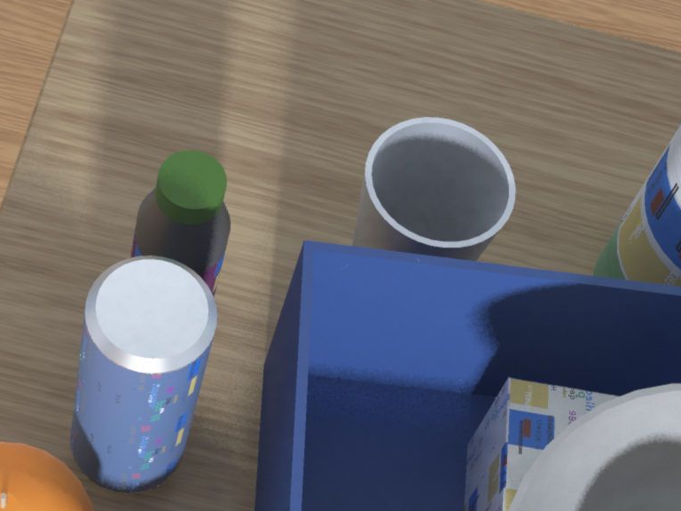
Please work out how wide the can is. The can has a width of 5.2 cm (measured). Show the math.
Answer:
Real span ≈ 5.2 cm (your figure)
No estimate is needed, so the answer is 5.2 cm.
